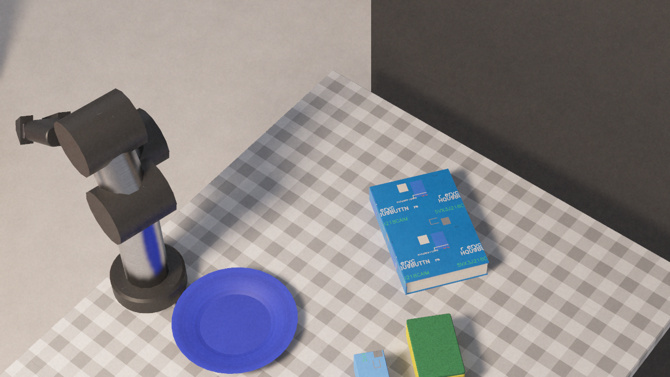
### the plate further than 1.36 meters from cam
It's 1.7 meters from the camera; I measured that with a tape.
yes

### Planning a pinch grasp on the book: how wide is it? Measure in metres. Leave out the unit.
0.12

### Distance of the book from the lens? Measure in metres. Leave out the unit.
1.75

